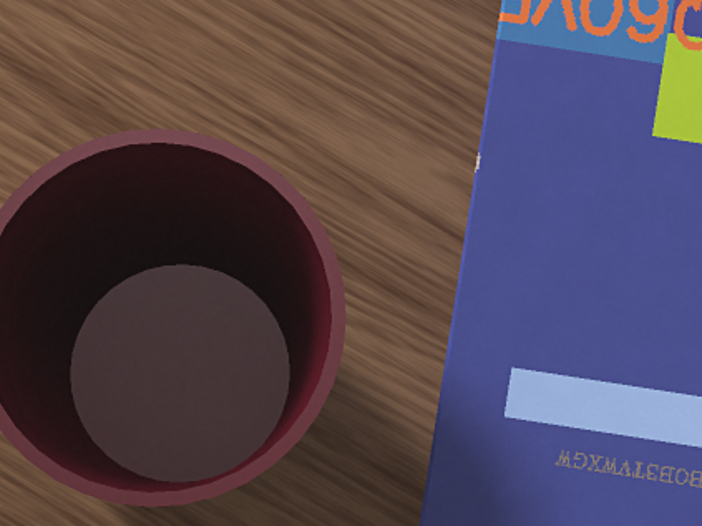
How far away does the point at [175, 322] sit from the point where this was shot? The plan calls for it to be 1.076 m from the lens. Close to 1.098 m.
